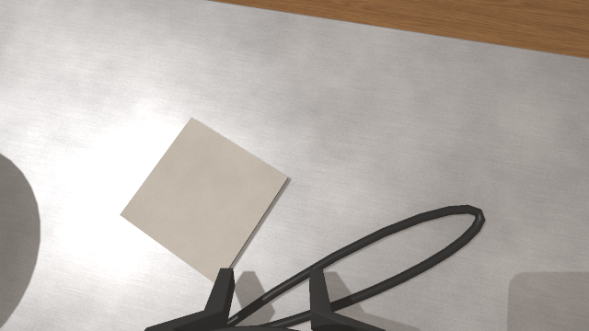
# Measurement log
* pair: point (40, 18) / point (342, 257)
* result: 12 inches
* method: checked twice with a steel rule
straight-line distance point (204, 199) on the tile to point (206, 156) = 1.2 inches.
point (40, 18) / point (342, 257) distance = 12 inches.
